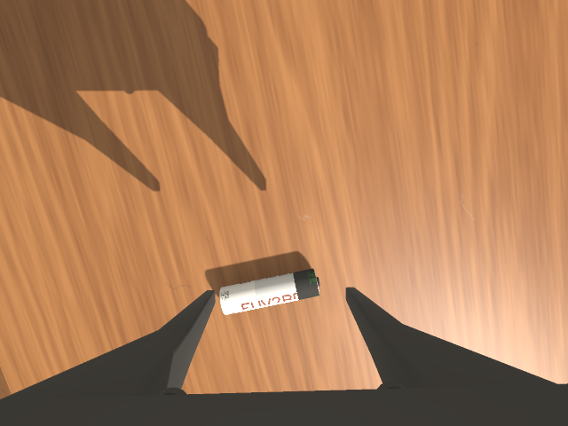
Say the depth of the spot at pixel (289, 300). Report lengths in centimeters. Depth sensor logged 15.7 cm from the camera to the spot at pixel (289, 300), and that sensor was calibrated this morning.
15.7 cm.
